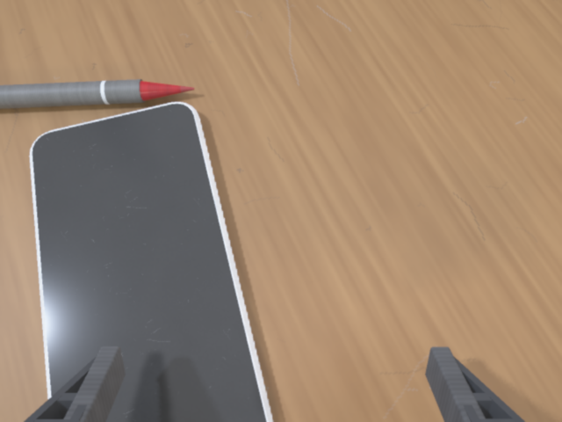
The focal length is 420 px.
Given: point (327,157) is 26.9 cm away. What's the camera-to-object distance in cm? 26.9 cm
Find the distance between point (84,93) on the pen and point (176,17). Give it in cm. 9.1 cm
